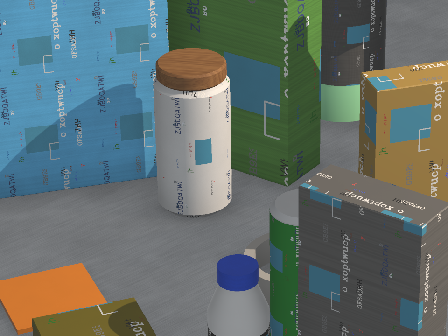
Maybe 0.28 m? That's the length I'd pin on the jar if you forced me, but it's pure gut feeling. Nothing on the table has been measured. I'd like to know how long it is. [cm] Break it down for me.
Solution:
Distance ≈ 151.7 cm
Endpoints: (190, 48), (195, 217)
Apparent span = sqrt((195 - 190)^2 + (217 - 48)^2) = 169 px
Focal length ≈ 1700 px
Physical span = distance * apparent span / focal length = 151.7 * 169 / 1700 = 15.1 cm
